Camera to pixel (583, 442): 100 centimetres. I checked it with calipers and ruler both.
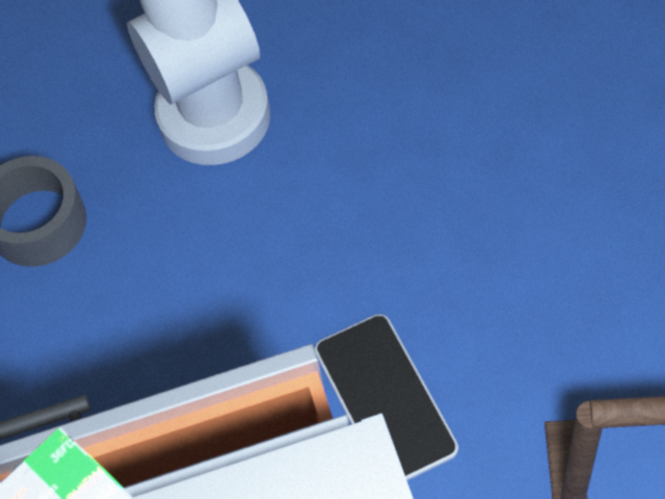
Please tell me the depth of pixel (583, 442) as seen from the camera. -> The camera is 100 centimetres from pixel (583, 442).
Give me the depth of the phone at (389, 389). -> 122.2 centimetres from the camera.
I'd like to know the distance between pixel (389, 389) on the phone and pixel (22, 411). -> I get 32.9 centimetres.
